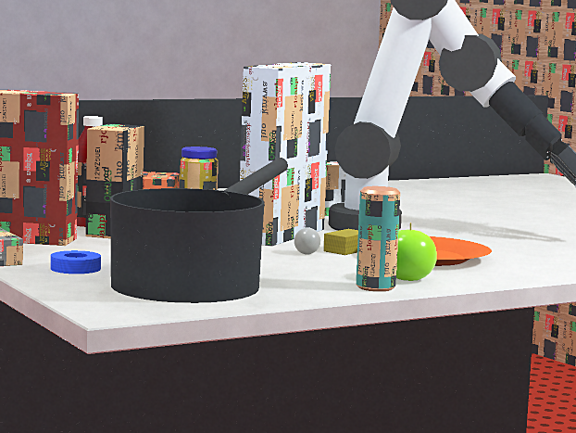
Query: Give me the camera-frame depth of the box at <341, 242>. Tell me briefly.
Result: Depth: 2.15 metres.
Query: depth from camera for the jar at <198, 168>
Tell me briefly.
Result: It's roughly 2.49 metres from the lens.
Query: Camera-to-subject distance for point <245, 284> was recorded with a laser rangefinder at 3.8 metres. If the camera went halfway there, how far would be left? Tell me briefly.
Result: It works out to 1.9 metres.
